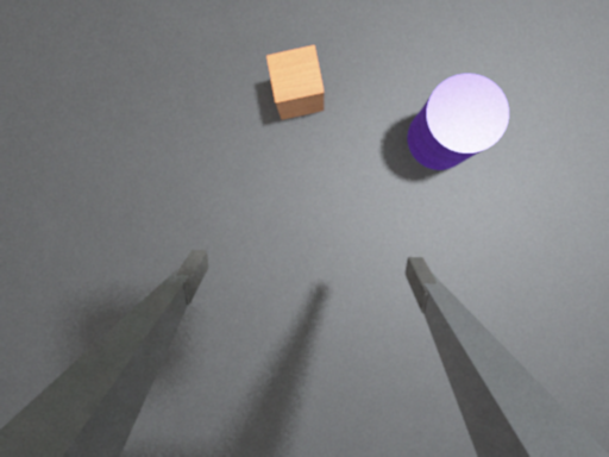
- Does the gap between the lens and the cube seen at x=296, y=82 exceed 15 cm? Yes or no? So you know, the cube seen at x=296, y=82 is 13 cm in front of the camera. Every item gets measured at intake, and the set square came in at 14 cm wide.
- No
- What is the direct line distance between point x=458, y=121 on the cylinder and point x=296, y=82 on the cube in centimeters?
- About 5.8 cm
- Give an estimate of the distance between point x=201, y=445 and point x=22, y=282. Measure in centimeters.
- About 10.3 cm
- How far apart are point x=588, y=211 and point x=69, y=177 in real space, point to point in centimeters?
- About 21.5 cm
